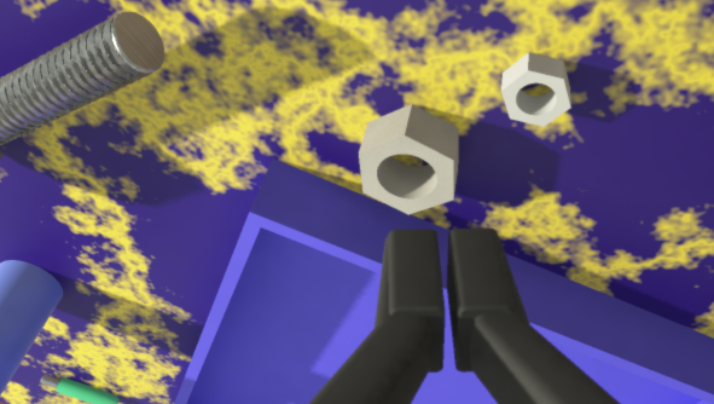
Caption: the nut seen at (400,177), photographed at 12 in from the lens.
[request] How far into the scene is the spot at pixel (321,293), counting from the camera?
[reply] 15.2 in.
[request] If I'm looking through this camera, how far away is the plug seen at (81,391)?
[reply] 20.5 in.
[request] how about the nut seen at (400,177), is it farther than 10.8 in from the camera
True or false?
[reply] True.
